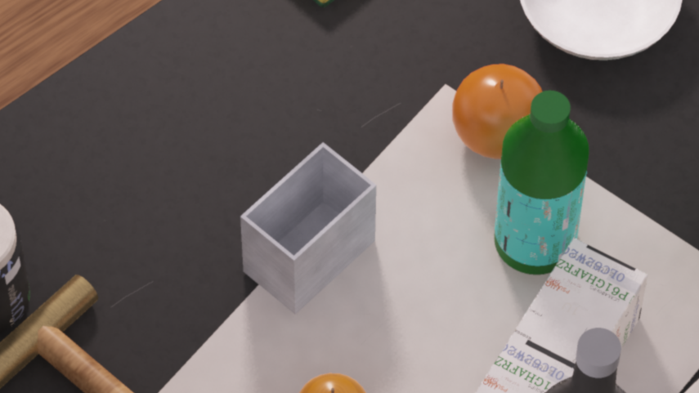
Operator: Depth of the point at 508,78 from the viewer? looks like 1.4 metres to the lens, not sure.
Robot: 2.41 metres.
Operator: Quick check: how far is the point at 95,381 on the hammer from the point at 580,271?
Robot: 0.39 metres.
